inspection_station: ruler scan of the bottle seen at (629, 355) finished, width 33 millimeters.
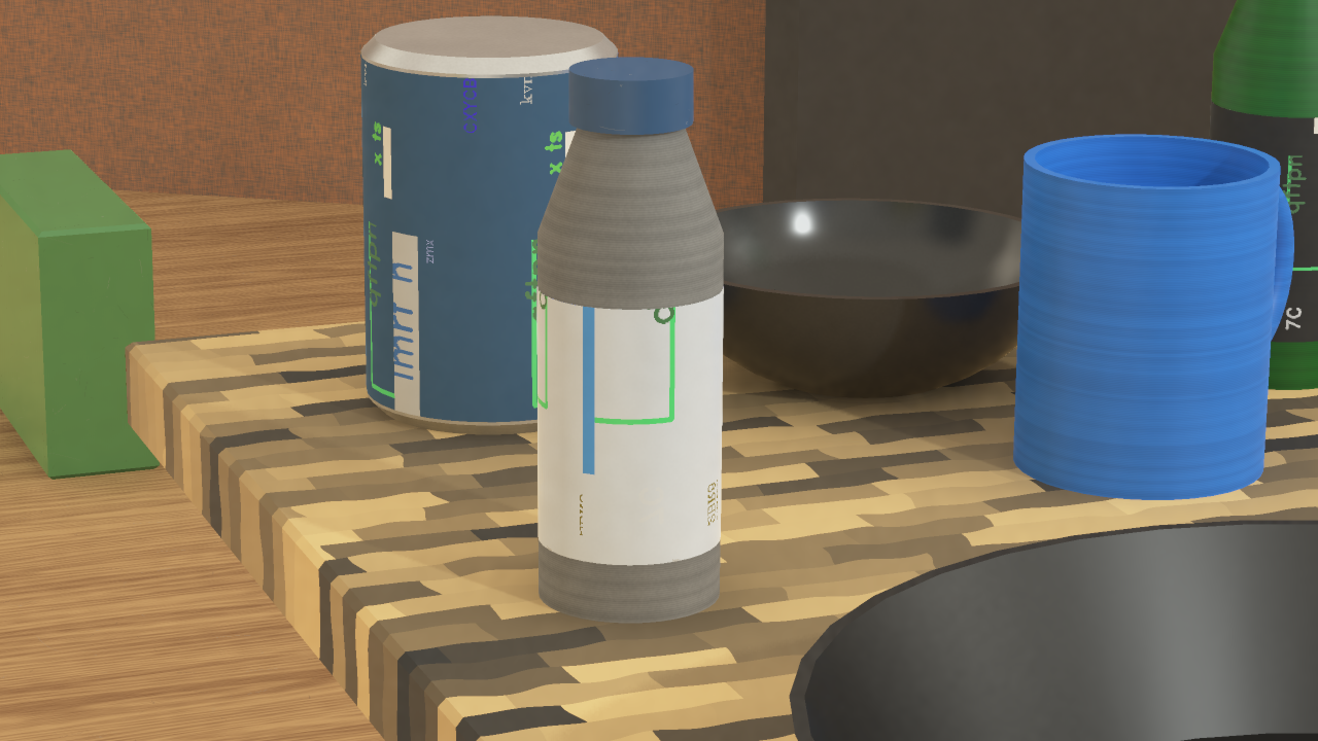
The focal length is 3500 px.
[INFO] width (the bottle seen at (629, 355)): 33 millimeters
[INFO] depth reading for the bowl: 825 millimeters
